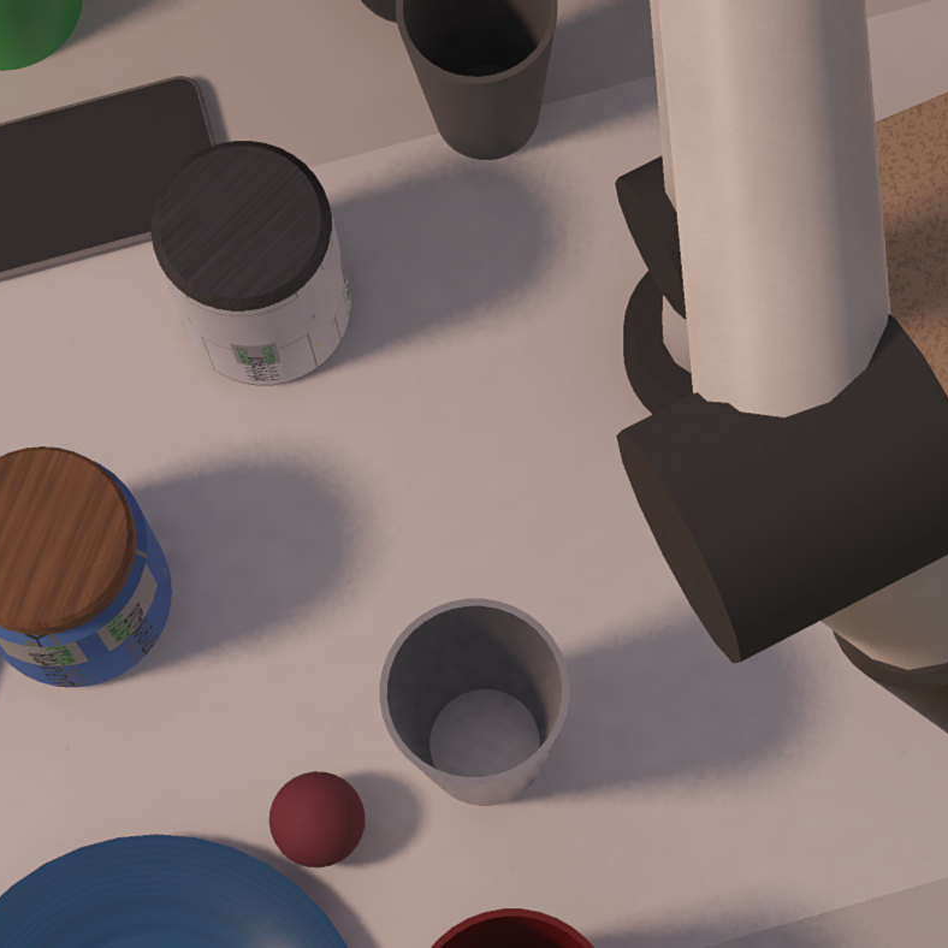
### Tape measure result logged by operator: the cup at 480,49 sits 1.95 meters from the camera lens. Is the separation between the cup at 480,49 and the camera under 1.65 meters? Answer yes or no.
no

